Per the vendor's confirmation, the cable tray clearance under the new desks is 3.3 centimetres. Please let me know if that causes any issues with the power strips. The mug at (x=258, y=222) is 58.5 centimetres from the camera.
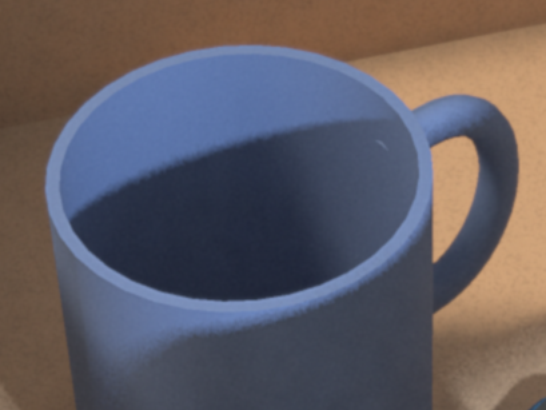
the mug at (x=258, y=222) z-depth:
58.5 centimetres
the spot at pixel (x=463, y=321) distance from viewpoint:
61.2 centimetres
